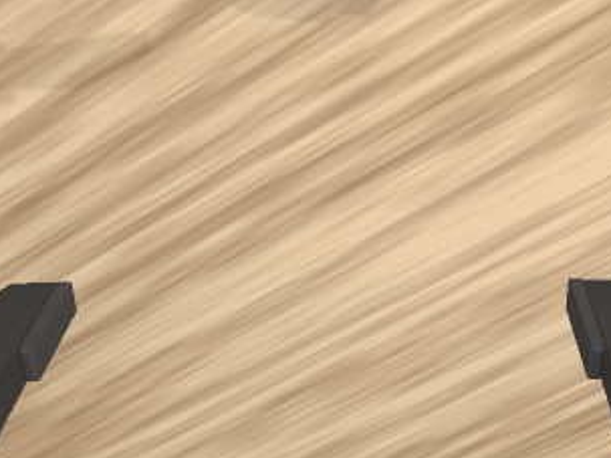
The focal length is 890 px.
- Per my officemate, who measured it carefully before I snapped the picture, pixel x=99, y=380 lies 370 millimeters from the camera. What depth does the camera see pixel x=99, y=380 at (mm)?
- 370 millimeters
